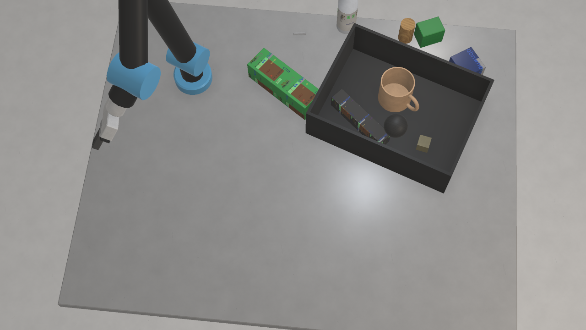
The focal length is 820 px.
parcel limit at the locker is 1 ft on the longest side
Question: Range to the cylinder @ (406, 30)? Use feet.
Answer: 7.3 ft

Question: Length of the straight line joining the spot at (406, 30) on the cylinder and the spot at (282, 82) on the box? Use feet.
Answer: 1.2 ft

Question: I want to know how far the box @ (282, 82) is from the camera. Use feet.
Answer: 7.1 ft

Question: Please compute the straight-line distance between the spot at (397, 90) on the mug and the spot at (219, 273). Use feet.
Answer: 2.3 ft

